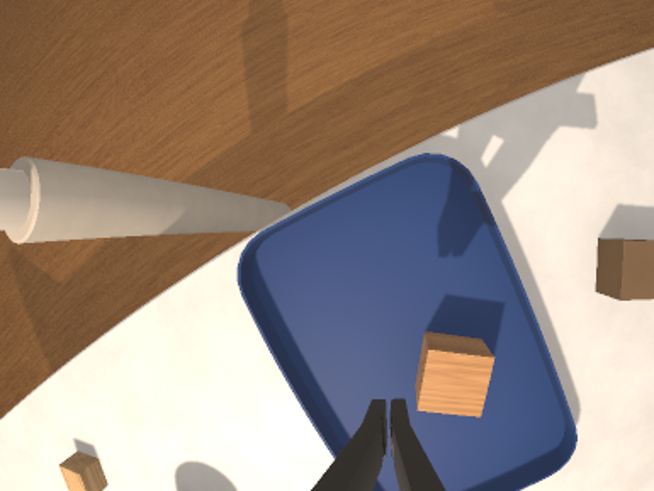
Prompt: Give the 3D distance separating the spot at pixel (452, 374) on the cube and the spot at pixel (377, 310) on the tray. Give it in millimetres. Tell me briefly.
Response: It comes to 72 millimetres.

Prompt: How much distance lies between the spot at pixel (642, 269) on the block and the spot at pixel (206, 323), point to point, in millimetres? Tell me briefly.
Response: They're about 328 millimetres apart.

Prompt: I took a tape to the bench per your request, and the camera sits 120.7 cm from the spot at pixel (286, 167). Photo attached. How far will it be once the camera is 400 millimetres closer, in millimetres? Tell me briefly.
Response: That would be 807 millimetres.

